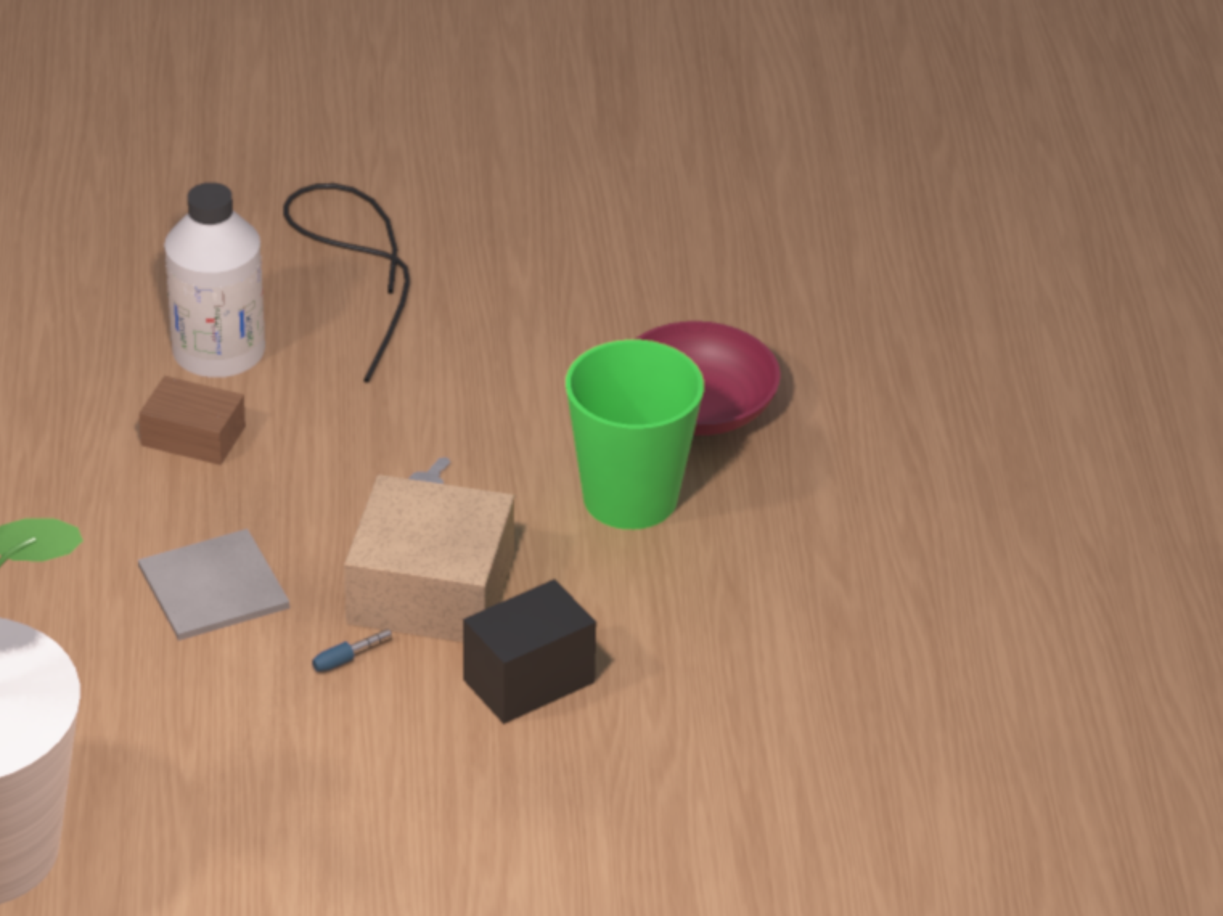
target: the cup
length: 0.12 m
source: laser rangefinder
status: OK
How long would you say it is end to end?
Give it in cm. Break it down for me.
Actual size = 12.0 cm (from the question)
No estimate is needed, so the answer is 12.0 cm.
